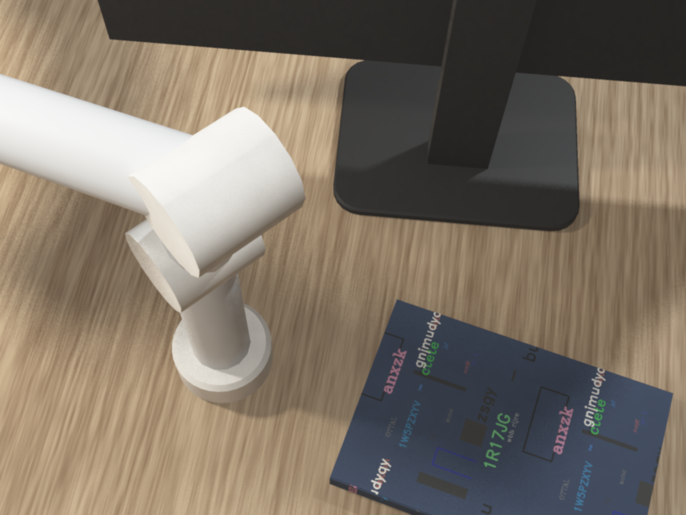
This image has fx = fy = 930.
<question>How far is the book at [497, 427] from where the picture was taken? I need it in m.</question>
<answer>Approx. 0.719 m</answer>
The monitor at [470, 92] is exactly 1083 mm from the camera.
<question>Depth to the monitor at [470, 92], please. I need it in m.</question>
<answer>1.083 m</answer>
